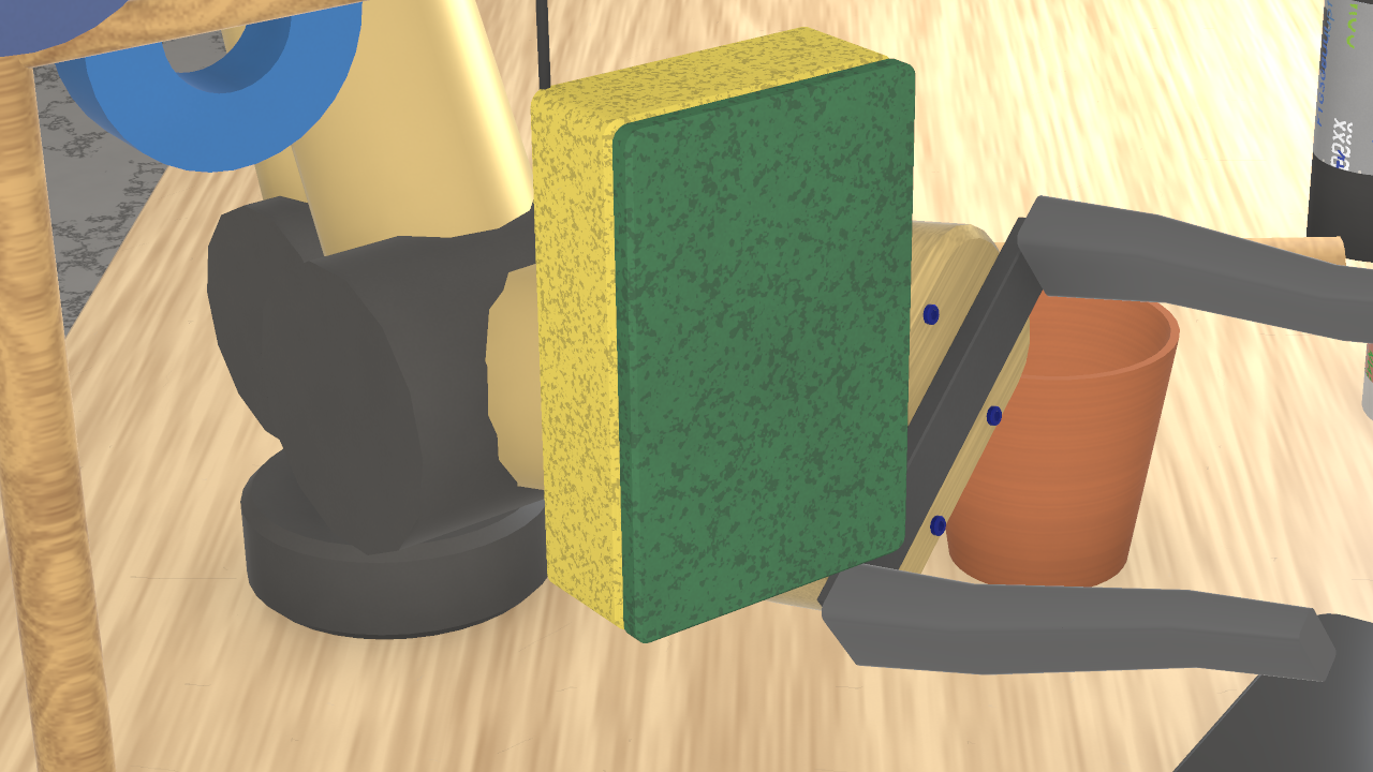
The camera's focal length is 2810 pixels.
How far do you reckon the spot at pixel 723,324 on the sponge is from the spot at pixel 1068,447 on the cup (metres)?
0.407
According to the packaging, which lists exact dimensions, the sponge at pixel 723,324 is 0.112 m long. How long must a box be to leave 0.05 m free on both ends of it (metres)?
0.212
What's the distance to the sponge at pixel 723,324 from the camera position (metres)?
0.536
